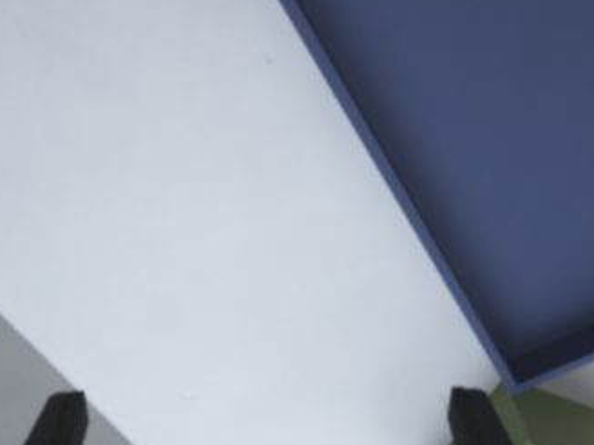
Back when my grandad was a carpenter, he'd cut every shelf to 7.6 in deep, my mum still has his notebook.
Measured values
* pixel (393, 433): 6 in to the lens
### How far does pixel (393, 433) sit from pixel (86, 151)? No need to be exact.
3 in

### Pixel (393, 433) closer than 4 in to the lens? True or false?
False

